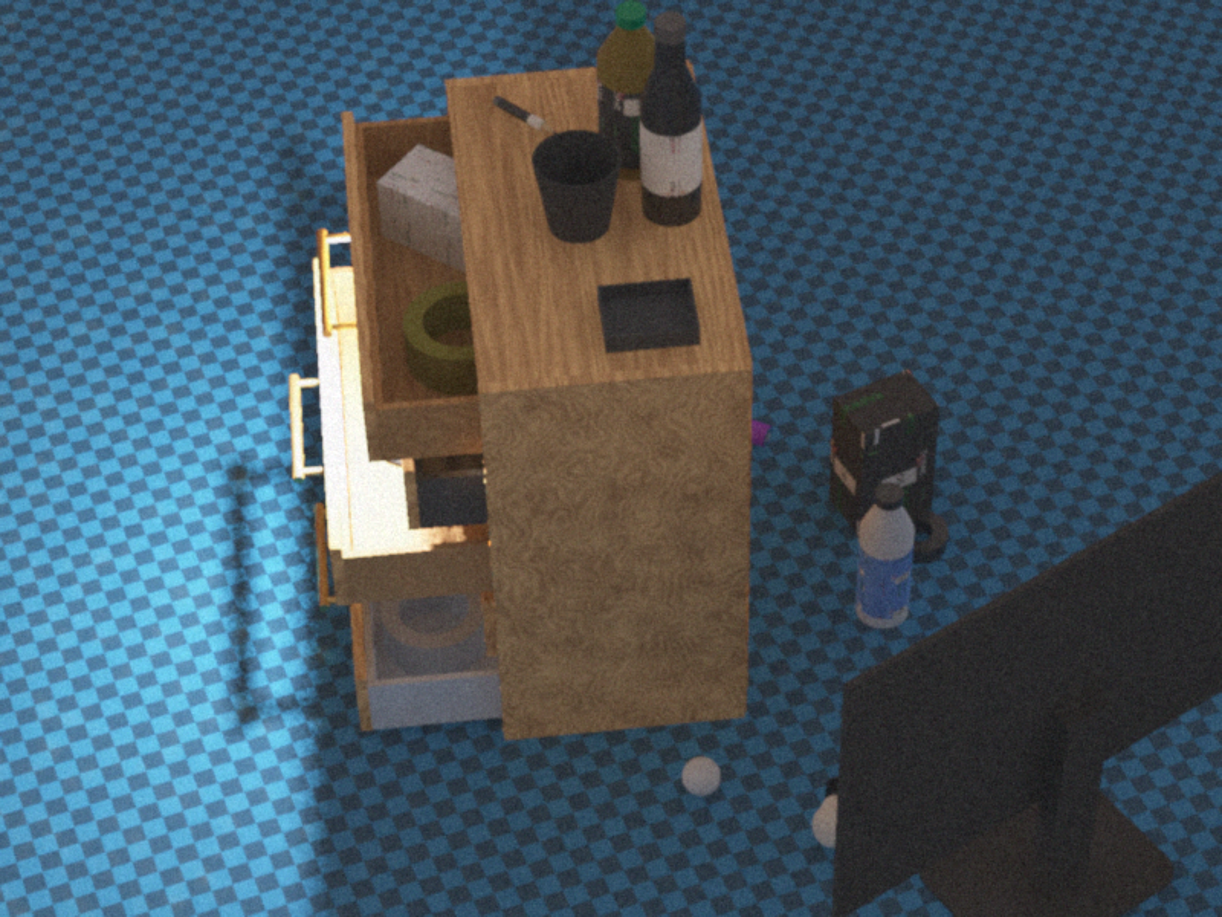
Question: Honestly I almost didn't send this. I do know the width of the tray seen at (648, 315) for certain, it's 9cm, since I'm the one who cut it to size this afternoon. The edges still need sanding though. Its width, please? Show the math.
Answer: Actual size = 9.0 cm (your figure)
Answer: 9.0 cm
